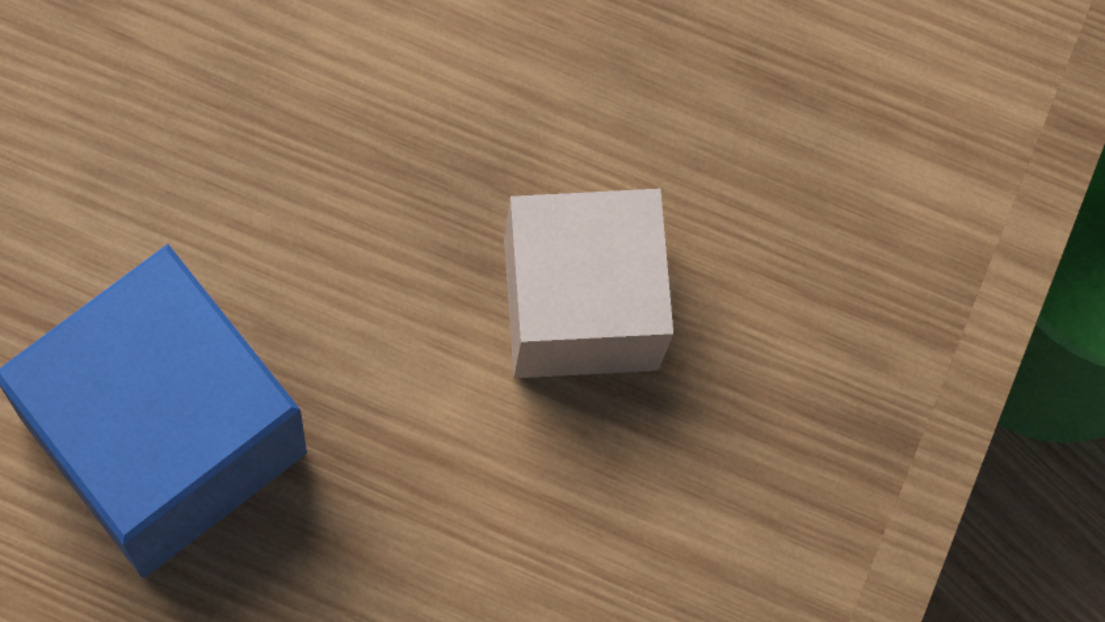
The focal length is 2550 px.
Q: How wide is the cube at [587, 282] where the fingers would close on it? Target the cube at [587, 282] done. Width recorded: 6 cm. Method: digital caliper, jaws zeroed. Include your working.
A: Physical span ≈ 6.0 cm (as stated)
There's nothing to calculate: the width is 6.0 cm.
